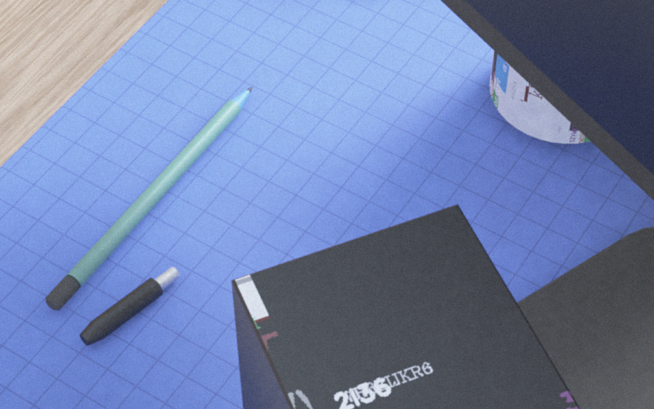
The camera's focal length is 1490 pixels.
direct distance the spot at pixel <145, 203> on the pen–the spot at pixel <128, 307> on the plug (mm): 54
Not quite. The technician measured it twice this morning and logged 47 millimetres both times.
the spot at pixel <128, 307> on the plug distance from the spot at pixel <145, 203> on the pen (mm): 47
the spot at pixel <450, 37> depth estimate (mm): 614
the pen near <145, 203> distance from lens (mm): 553
